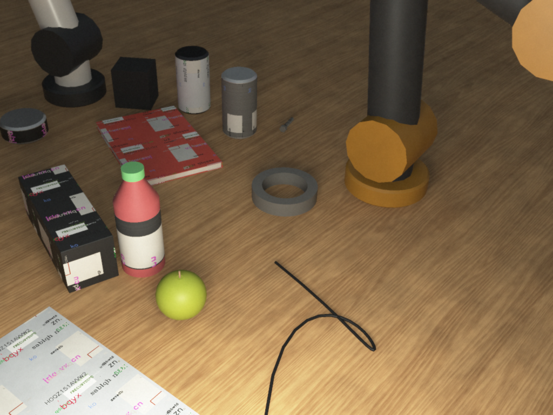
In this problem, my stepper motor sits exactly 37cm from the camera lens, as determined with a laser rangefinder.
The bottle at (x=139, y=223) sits 89cm from the camera.
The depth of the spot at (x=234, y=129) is 126cm.
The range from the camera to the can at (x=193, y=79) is 130cm.
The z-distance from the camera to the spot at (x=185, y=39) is 166cm.
